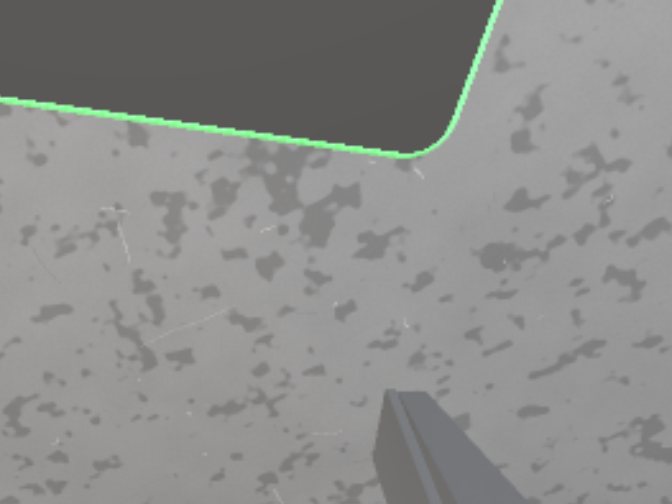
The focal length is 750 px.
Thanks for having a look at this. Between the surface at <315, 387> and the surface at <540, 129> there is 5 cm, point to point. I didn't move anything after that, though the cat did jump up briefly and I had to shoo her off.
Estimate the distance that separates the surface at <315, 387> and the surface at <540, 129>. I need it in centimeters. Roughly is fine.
I'll go with the given 5 cm.
